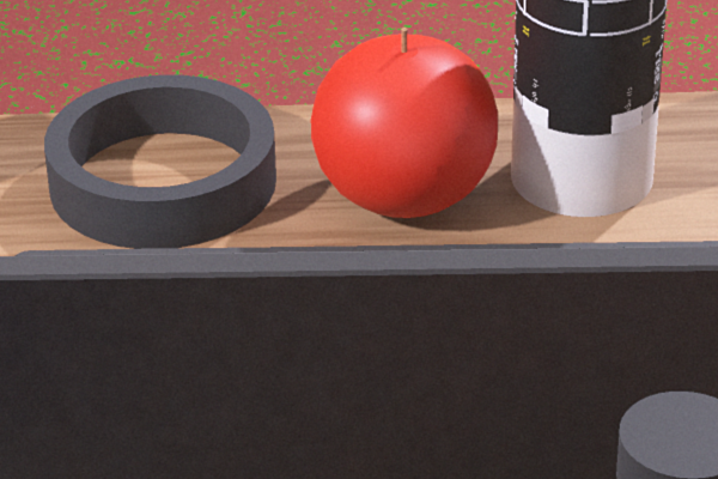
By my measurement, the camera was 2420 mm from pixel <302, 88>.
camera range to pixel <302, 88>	2420 mm
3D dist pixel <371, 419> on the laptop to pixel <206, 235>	304 mm
